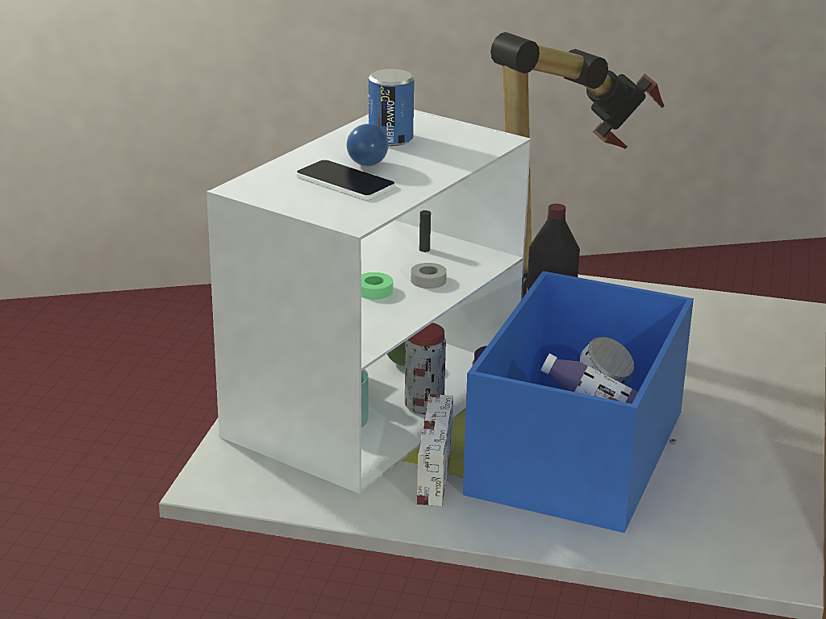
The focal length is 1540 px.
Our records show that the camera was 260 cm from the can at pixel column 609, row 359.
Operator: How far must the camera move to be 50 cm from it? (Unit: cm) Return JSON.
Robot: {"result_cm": 210}
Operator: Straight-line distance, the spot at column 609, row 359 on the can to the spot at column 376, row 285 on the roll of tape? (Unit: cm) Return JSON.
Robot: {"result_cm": 43}
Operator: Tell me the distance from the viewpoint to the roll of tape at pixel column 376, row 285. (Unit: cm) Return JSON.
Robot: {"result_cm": 270}
